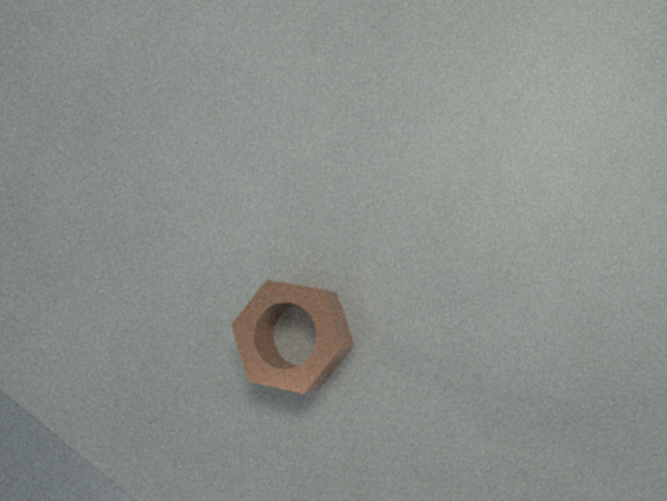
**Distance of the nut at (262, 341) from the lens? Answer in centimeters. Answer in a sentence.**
Along the camera's viewing axis, the nut at (262, 341) is 24.2 cm out.

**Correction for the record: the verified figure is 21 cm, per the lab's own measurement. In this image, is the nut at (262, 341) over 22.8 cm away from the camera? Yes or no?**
no

